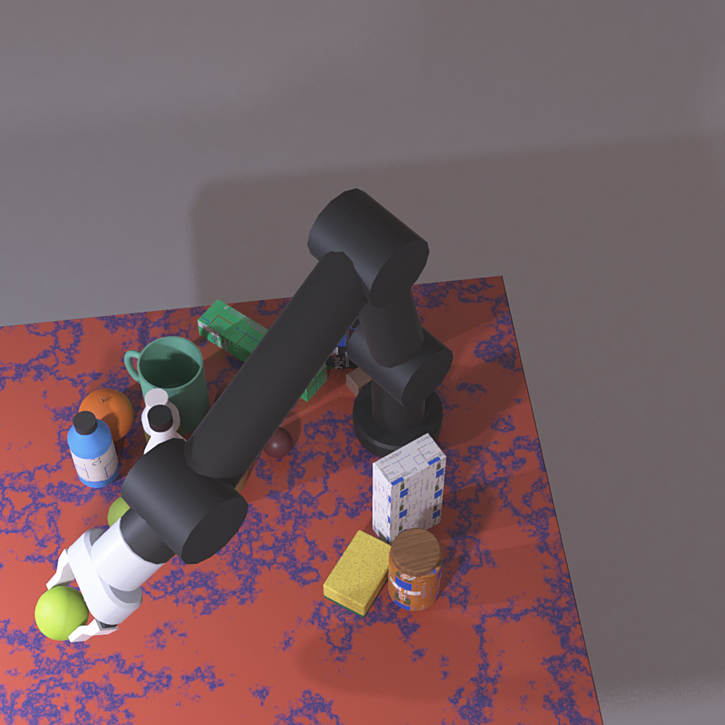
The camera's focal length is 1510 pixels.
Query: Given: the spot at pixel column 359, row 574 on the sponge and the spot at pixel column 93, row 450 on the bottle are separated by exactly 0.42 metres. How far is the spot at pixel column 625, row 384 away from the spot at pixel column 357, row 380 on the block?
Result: 1.1 metres
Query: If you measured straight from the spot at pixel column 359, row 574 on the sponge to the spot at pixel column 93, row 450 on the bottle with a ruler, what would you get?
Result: 0.42 metres
